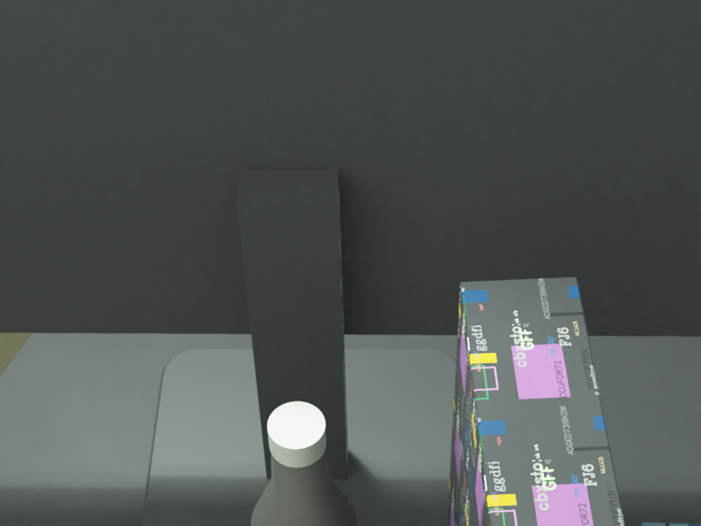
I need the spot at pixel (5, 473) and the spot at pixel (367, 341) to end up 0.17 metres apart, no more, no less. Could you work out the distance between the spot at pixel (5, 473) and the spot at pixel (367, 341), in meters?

0.278 metres

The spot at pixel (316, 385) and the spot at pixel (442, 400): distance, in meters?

0.151 metres

